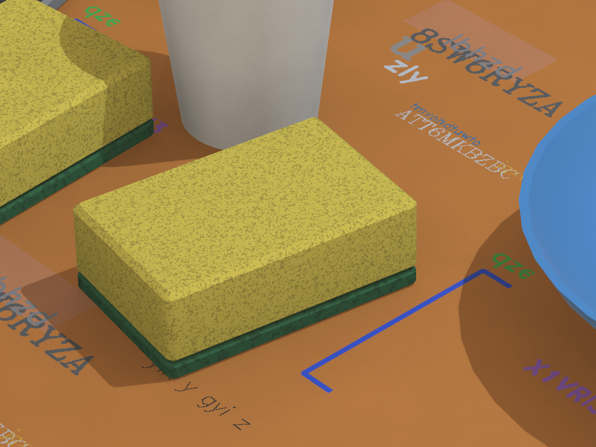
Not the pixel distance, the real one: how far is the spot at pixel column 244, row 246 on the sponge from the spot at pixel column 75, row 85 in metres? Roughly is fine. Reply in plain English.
It's about 0.11 m.
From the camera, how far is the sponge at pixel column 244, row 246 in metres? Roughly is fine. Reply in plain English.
It's 0.99 m away.
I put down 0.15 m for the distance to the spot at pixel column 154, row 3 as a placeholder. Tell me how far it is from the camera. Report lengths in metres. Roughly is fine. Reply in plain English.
1.17 m, roughly.
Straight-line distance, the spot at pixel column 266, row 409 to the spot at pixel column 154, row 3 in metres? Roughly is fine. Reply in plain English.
approx 0.24 m
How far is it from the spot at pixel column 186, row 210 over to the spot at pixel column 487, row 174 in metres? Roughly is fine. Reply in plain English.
It's about 0.12 m.
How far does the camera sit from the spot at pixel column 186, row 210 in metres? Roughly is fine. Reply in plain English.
I'd say 1.01 m.
